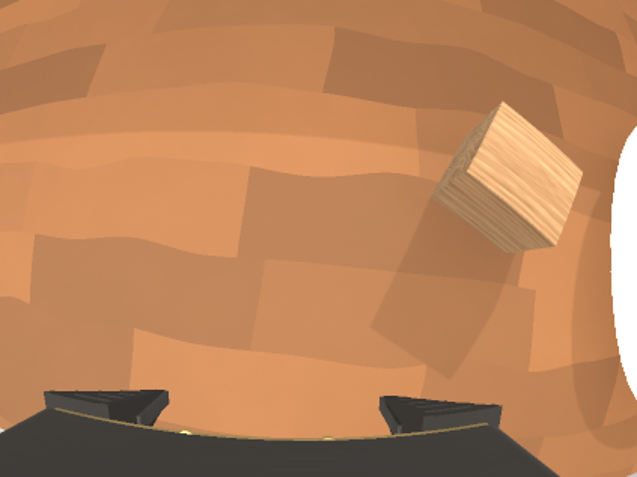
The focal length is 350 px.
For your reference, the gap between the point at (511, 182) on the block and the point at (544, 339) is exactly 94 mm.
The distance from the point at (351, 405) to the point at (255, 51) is 186 mm.
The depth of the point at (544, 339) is 152 mm.
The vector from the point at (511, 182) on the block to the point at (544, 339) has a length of 94 mm.
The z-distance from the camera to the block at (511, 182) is 117 mm.
